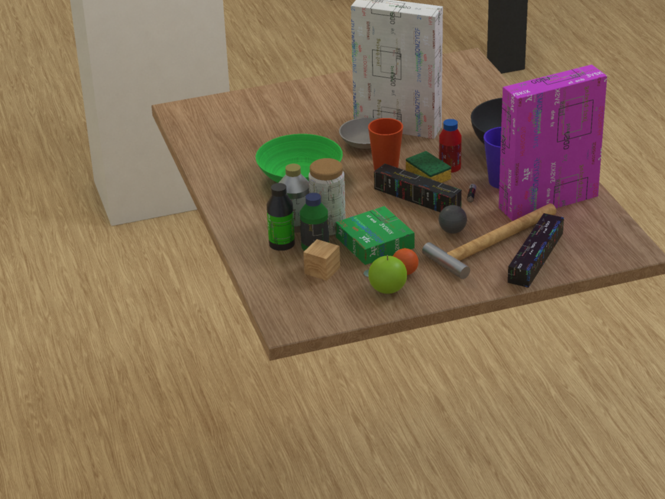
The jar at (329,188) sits 10.1 ft from the camera.
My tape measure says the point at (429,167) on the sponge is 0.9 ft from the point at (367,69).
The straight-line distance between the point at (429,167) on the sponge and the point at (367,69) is 0.9 ft.
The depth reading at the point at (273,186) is 9.8 ft.
